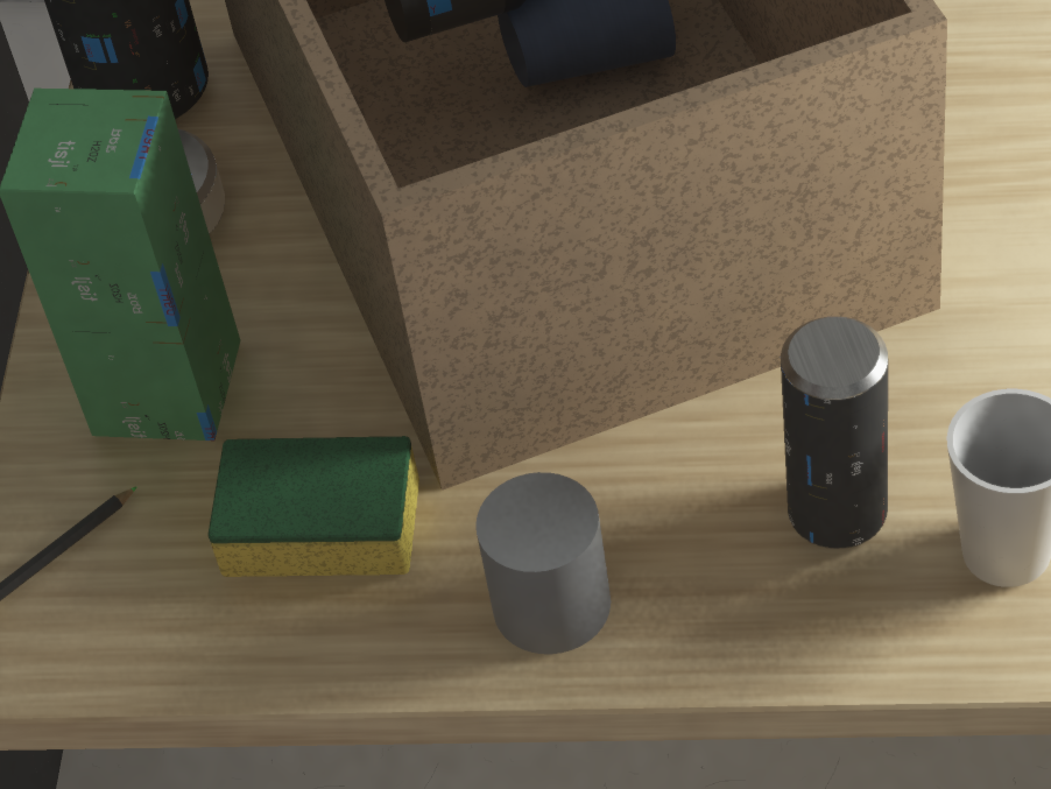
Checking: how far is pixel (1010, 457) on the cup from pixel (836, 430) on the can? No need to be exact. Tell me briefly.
Going straight from pixel (1010, 457) on the cup to pixel (836, 430) on the can covers 0.1 meters.
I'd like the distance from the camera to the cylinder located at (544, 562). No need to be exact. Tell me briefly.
The cylinder located at (544, 562) has a depth from the camera of 1.3 meters.
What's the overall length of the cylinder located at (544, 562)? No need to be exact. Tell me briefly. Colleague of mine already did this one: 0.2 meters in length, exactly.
The true length of the cylinder located at (544, 562), not its pixel size, is 0.2 meters.
